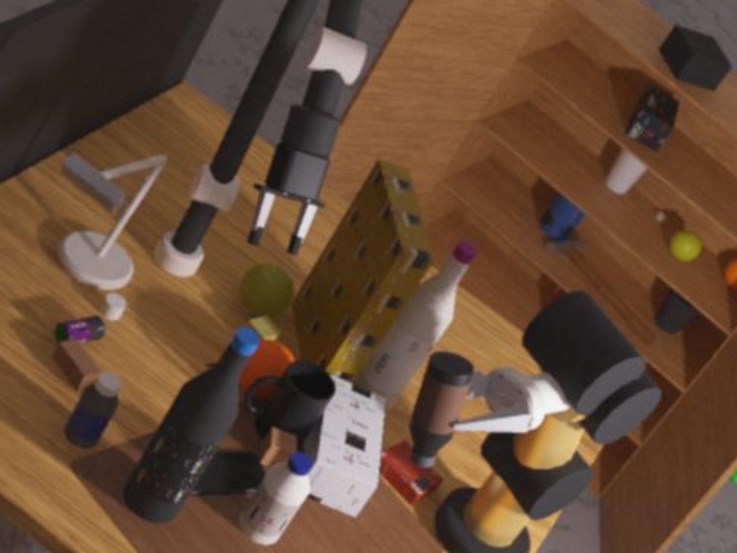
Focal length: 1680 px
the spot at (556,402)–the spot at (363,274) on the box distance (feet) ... 1.3
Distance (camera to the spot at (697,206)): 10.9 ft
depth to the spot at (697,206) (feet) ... 10.9
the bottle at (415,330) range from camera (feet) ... 7.9
